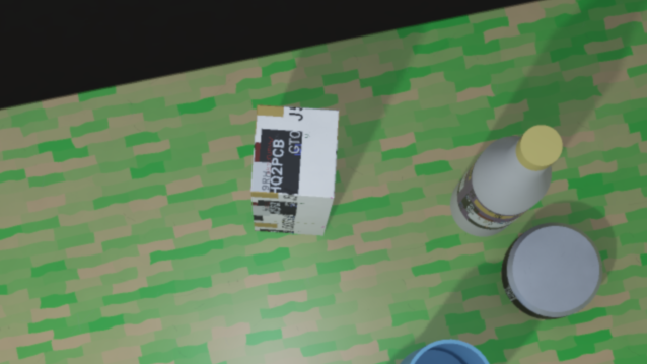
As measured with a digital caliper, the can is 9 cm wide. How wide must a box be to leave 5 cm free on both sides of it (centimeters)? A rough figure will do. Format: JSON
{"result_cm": 19}
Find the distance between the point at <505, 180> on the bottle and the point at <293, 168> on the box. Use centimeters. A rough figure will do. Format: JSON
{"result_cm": 17}
